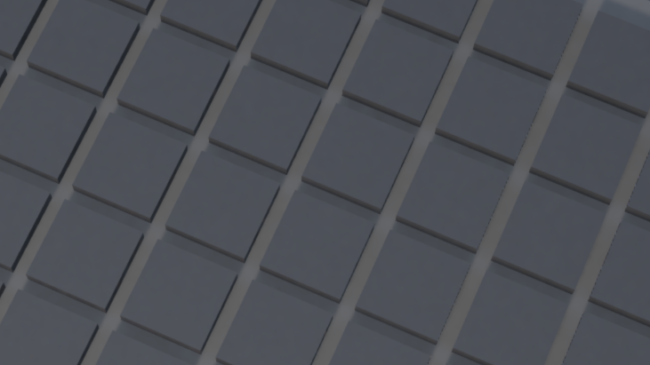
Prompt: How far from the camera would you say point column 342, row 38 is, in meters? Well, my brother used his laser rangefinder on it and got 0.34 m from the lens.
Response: 0.34 m

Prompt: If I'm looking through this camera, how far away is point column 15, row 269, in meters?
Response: 0.326 m

